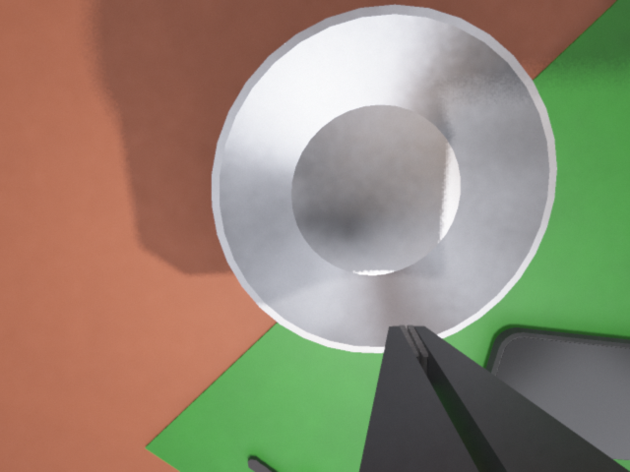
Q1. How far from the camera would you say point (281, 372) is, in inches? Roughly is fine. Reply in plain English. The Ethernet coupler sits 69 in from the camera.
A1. The camera is 7 in from point (281, 372).

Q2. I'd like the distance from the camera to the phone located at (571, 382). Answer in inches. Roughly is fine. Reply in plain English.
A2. Its depth is about 7 in.

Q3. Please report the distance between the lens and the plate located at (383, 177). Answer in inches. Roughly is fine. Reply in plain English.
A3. Close to 6 in.

